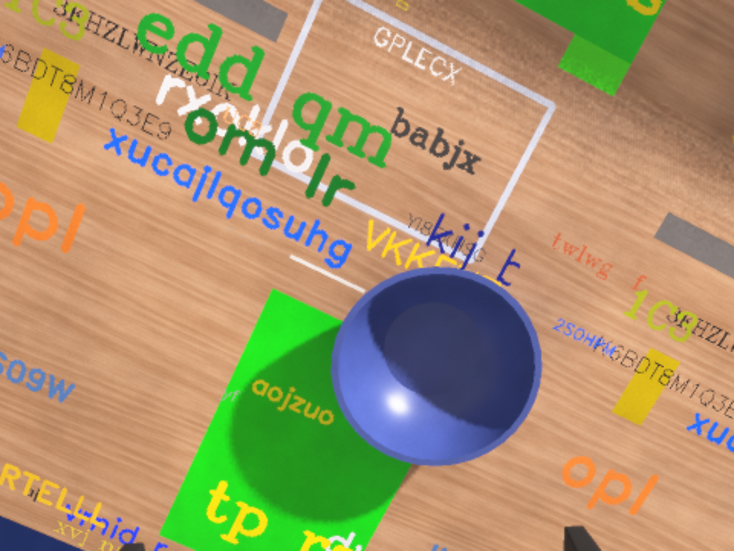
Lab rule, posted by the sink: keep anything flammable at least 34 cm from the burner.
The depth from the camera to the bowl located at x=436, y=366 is 27 cm.
